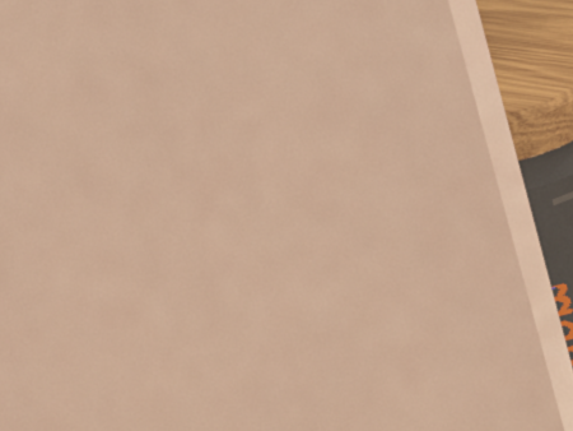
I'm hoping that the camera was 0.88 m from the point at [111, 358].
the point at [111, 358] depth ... 0.69 m.
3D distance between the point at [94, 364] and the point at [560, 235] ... 0.15 m.
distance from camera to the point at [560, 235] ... 0.79 m.
